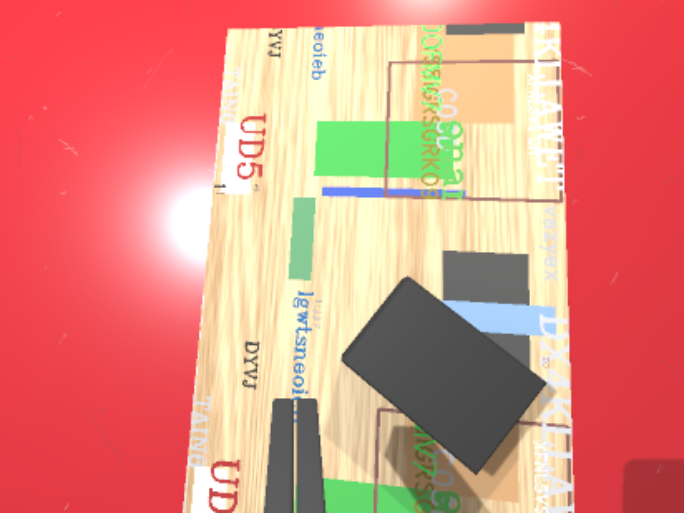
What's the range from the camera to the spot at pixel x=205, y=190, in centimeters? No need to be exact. 28
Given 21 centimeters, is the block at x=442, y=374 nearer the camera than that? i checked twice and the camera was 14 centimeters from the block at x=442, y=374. Yes.
